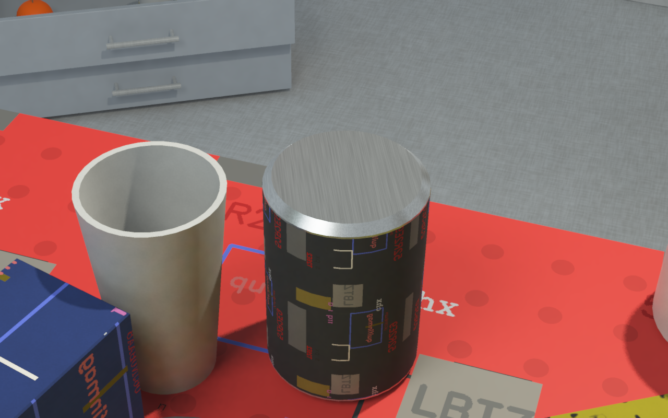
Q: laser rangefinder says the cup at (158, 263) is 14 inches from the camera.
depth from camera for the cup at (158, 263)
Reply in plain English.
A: I'll go with the given 14 inches.
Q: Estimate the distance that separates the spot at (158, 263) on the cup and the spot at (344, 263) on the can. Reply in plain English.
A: 2.2 inches
